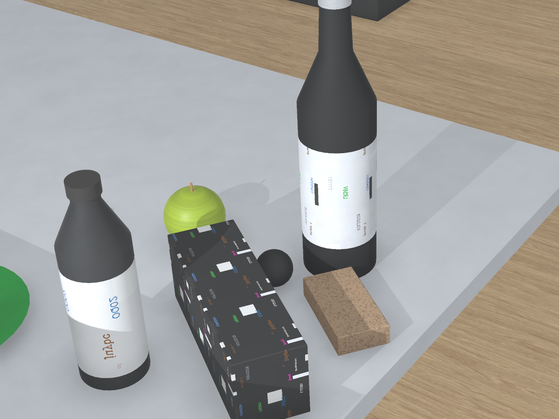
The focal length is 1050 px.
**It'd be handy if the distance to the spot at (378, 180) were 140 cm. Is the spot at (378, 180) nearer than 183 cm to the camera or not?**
yep

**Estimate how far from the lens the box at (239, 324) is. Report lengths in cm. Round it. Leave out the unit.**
90

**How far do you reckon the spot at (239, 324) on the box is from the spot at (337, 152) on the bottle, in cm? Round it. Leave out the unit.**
20

